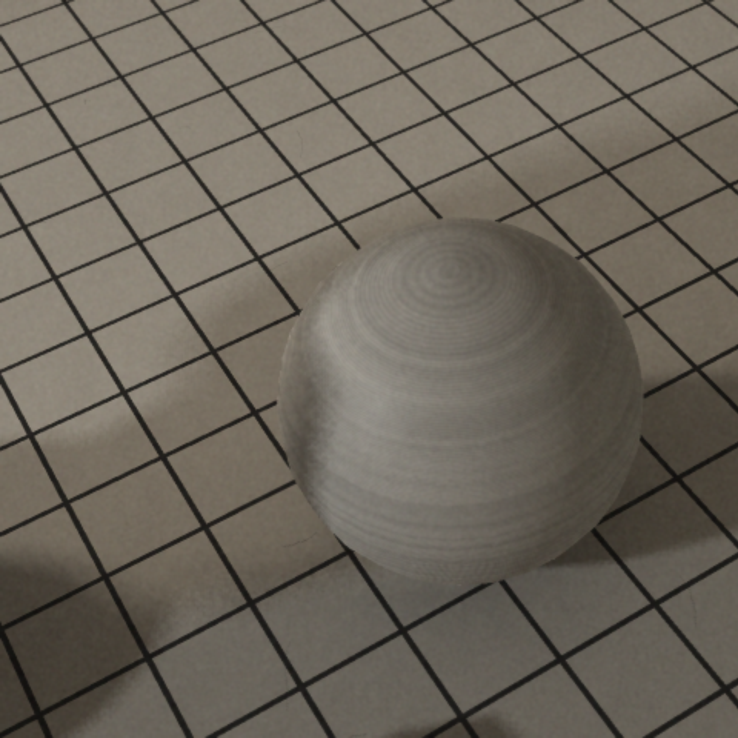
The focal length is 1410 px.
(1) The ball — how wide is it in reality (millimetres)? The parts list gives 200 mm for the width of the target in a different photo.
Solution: Close to 64 mm.
